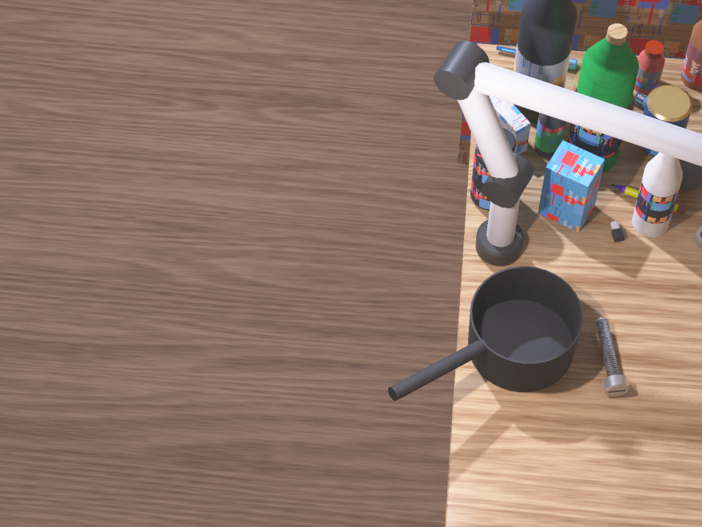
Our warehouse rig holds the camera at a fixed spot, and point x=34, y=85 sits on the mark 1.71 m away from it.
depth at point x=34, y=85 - 1.71 m.
